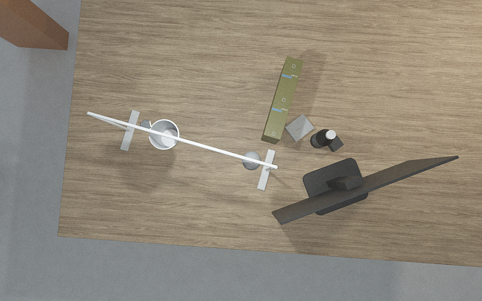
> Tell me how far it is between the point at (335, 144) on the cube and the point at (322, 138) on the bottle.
0.15 m
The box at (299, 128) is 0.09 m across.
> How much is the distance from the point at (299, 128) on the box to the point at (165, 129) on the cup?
0.53 m
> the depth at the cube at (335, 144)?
1.46 m
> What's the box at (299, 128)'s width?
0.09 m
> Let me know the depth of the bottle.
1.33 m
